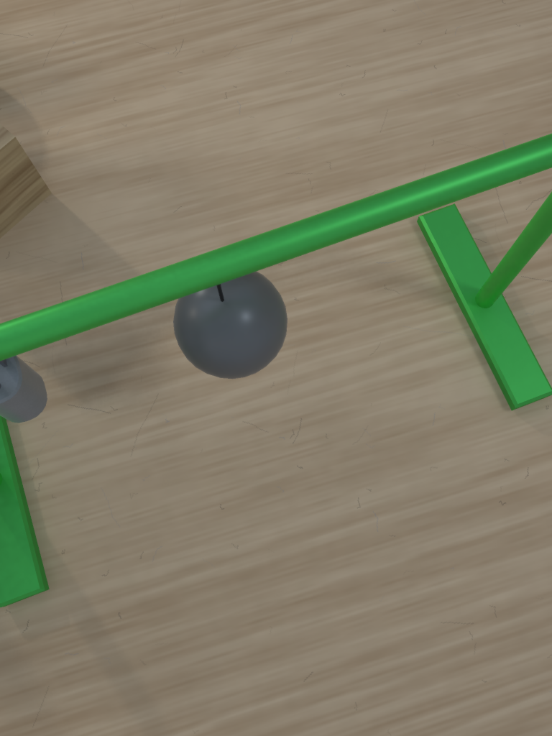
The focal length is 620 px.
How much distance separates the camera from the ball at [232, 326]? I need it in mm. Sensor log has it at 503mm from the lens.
503mm

